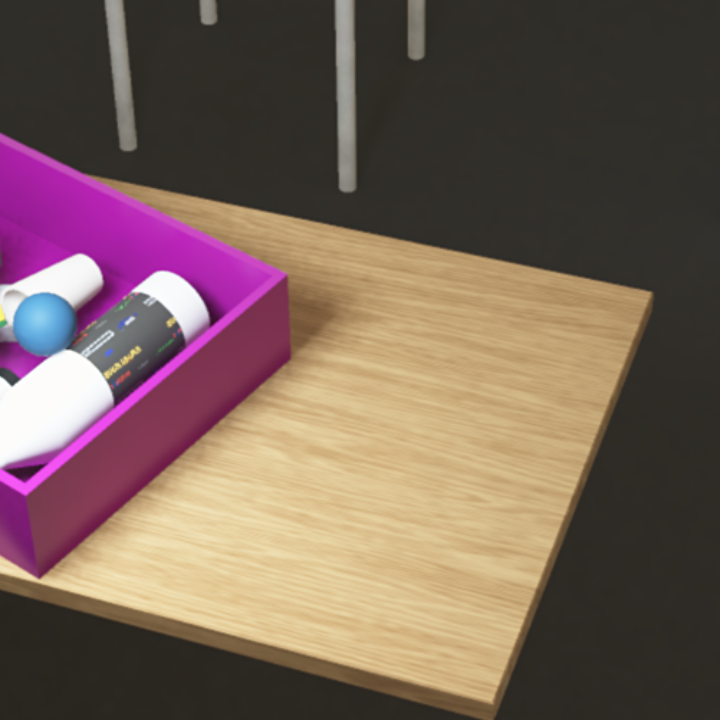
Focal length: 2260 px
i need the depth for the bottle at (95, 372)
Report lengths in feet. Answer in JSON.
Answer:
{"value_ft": 7.6}
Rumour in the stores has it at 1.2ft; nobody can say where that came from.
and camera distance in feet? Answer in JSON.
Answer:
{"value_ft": 7.6}
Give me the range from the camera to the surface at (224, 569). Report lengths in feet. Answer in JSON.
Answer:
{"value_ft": 7.3}
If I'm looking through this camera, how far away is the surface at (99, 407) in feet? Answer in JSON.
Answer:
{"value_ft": 7.6}
